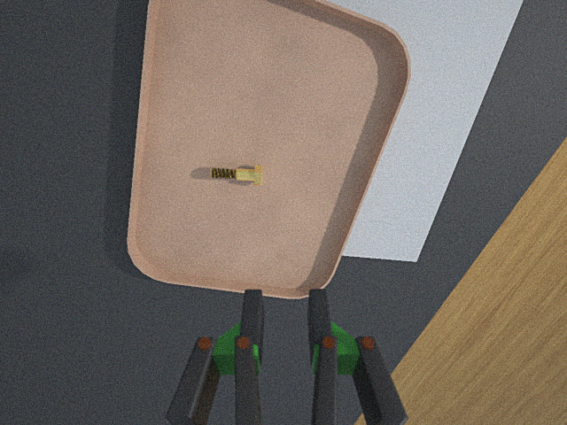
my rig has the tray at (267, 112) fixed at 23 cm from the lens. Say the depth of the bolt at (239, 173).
About 23 cm.

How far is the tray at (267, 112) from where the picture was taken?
23 cm.

